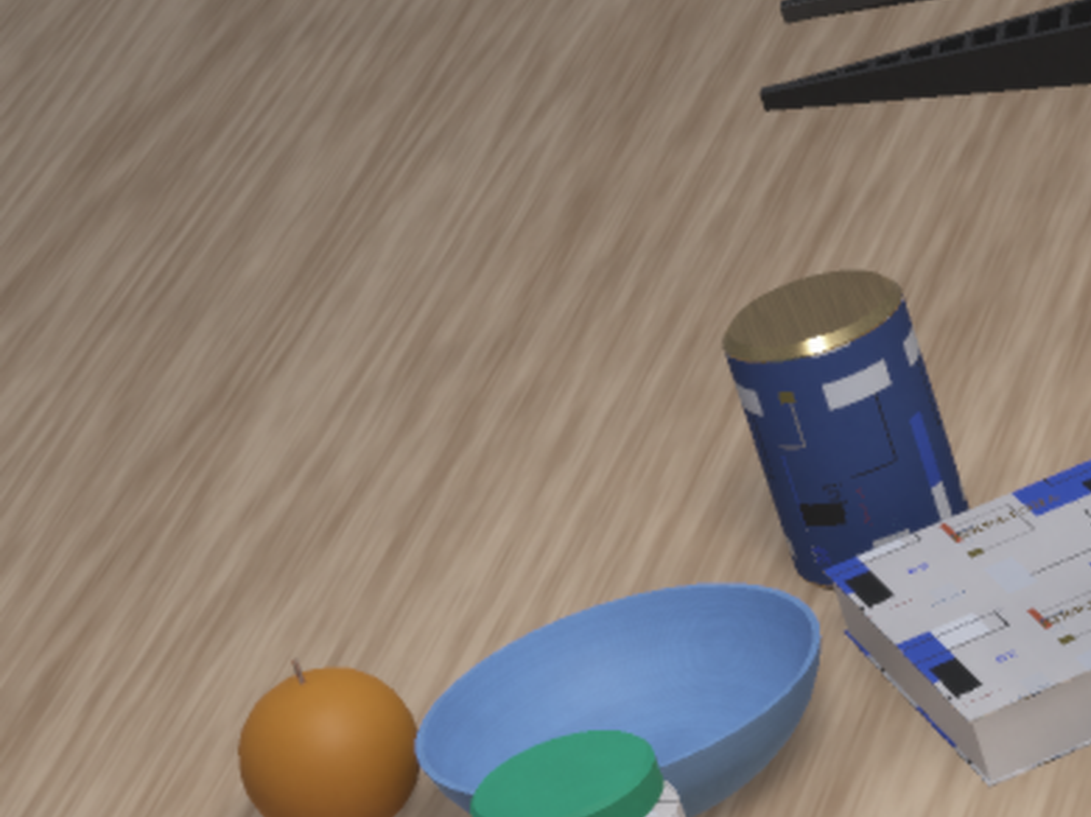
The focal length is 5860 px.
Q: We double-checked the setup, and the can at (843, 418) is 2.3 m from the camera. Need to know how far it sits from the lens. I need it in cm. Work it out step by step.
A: Distance ≈ 230.0 cm (as stated)
Answer: 230.0 cm
